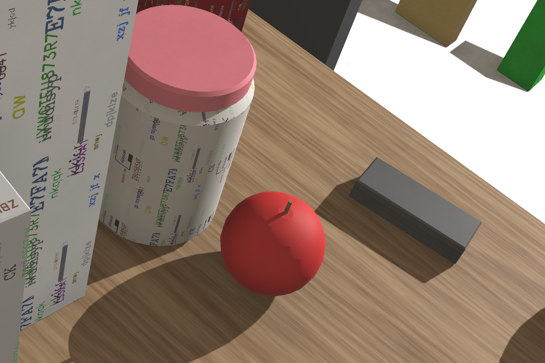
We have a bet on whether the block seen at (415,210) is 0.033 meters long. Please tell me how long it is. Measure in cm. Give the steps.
Depth ≈ 59.6 cm
Endpoints: (360, 175), (468, 243)
Size in pixels = √((468 − 360)² + (243 − 175)²) = 128 px
Focal length ≈ 860 px
Actual size = depth × size in pixels ÷ focal length = 59.6 × 128 ÷ 860 = 8.9 cm
